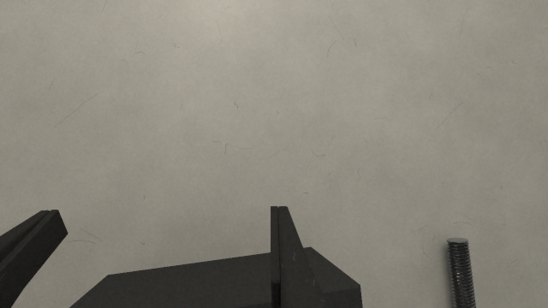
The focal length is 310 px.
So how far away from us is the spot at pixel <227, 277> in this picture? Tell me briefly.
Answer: The depth of the spot at pixel <227, 277> is 19.2 cm.
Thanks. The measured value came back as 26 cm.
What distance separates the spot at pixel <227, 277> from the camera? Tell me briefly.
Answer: The spot at pixel <227, 277> sits 26 cm from the camera.
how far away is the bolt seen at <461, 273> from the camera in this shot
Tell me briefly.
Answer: Measured from the camera, the bolt seen at <461, 273> is 33.9 cm away.
